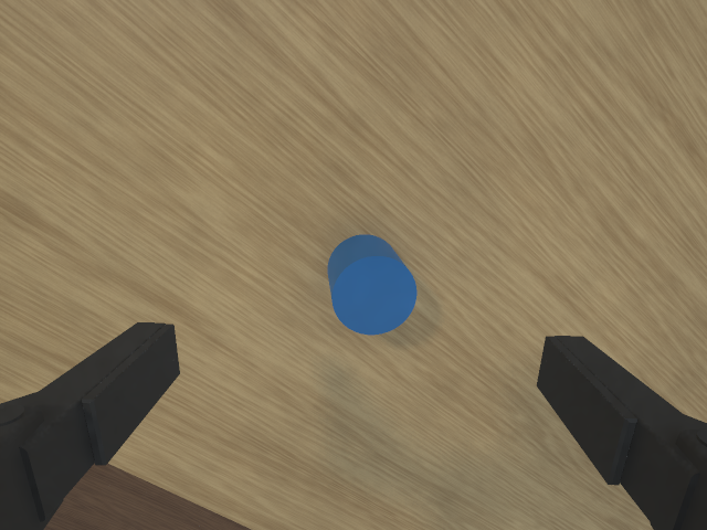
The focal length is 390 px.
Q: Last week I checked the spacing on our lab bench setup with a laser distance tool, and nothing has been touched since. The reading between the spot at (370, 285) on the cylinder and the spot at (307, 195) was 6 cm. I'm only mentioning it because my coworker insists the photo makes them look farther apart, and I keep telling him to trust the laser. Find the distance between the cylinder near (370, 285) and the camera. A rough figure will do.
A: 18 cm
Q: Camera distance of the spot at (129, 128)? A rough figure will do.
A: 18 cm
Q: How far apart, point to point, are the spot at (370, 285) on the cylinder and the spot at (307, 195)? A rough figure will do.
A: 6 cm
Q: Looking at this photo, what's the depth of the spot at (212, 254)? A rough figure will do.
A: 21 cm
